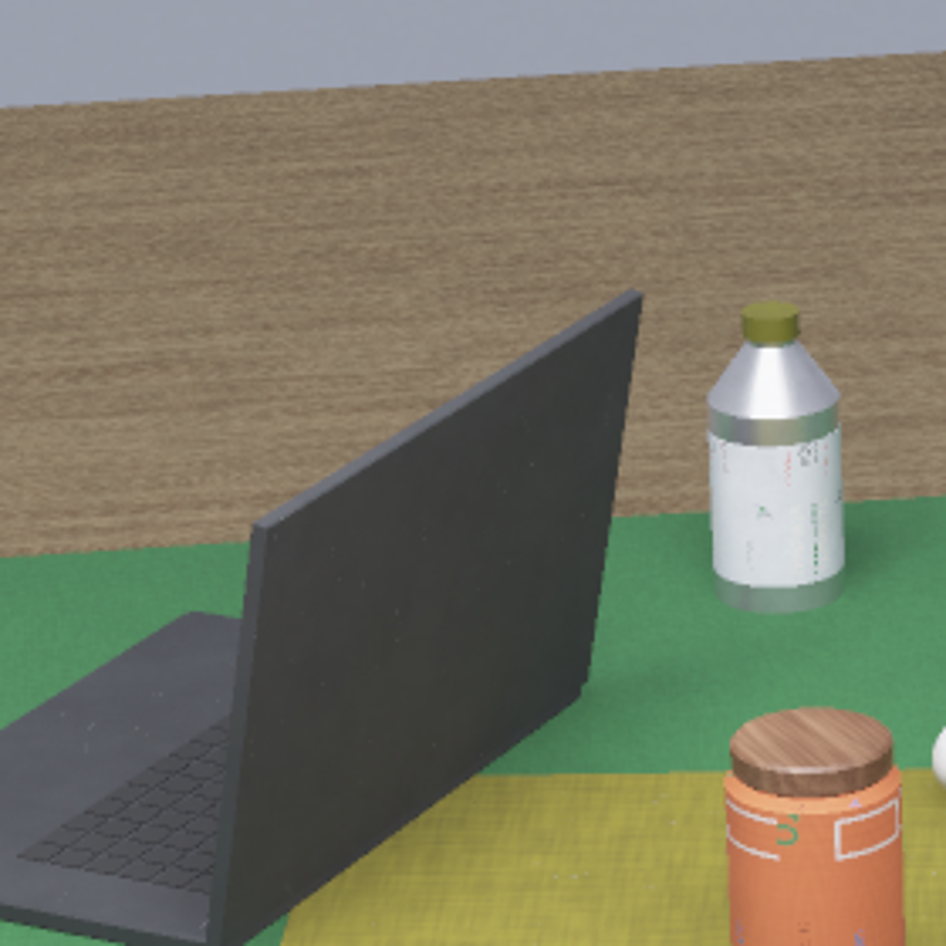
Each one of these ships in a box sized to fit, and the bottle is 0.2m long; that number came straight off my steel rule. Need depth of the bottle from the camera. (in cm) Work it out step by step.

Actual size = 20.0 cm (your figure)
Opposite edges: (770, 302), (780, 612)
Size in pixels = √((780 - 770)² + (612 - 302)²) = 310 px
Focal length ≈ 5680 px
Depth = focal length · actual size / size in pixels = 5680 · 20.0 / 310 = 366.5 cm
